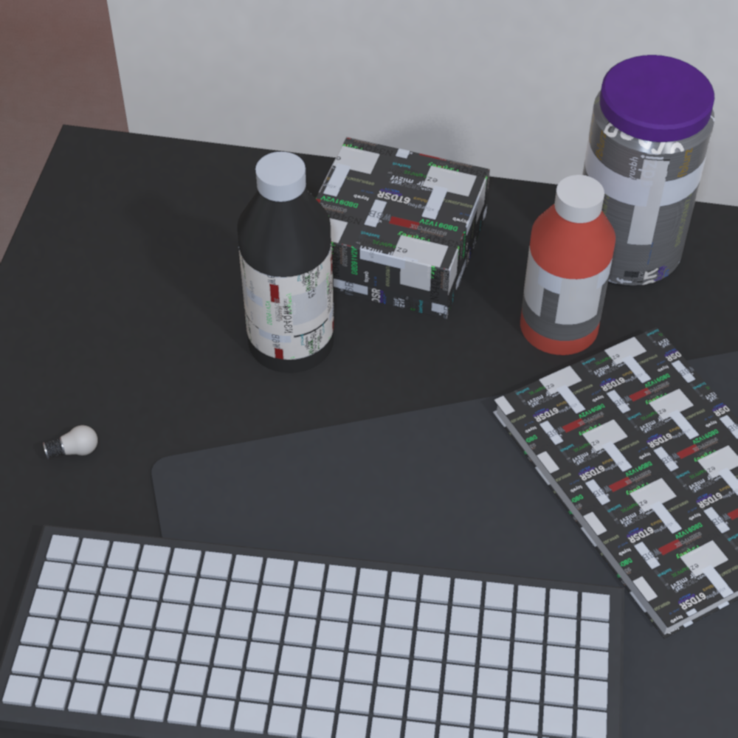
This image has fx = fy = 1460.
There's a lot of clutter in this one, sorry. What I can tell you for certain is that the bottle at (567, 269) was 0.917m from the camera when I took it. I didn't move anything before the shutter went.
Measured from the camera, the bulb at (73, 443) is 0.917m away.
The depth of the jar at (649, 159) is 0.922m.
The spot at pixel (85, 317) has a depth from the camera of 1.002m.
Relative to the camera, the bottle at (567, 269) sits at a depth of 0.917m.
